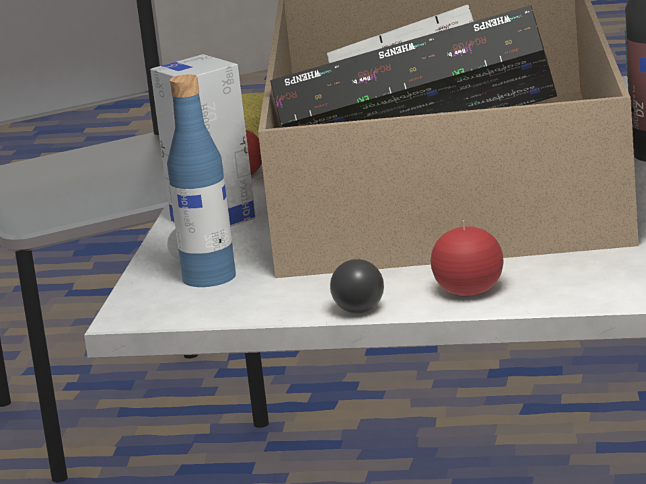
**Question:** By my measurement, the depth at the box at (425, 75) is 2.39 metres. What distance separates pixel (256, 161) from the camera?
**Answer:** Measured from the camera, pixel (256, 161) is 2.69 metres away.

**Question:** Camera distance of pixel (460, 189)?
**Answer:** The range from the camera to pixel (460, 189) is 2.33 metres.

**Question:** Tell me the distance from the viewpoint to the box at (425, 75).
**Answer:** The camera depth at the box at (425, 75) is 2.39 metres.

